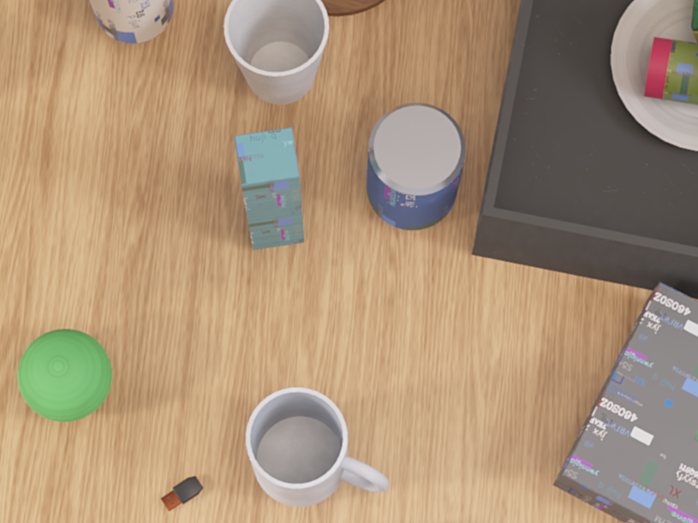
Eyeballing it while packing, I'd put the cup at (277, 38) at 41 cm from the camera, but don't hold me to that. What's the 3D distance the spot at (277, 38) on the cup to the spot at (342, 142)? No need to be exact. approx. 10 cm
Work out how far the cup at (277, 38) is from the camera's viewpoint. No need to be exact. approx. 151 cm
